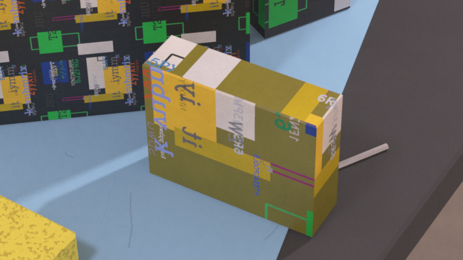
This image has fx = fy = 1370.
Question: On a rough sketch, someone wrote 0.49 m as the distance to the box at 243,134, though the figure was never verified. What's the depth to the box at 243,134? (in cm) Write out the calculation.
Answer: Actual size ≈ 9.8 cm
Opposite edges: (145, 102), (338, 170)
Size in pixels = √((338 − 145)² + (170 − 102)²) = 205 px
Distance from the camera = focal length × actual size / size in pixels = 1370 × 9.8 / 205 = 65.5 cm
